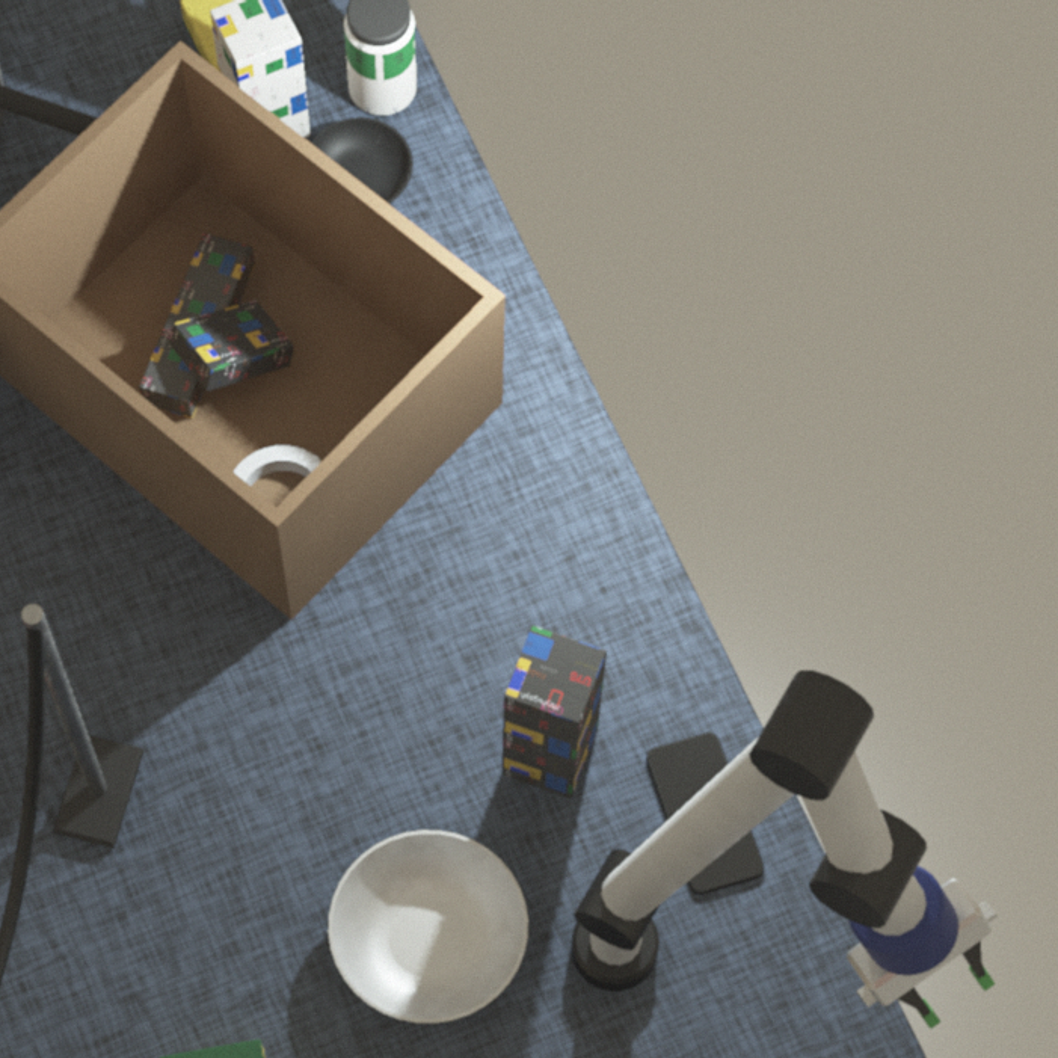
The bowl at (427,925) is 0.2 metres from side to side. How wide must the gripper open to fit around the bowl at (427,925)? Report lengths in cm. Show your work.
True size ≈ 20.0 cm (given)
Answer: 20.0 cm
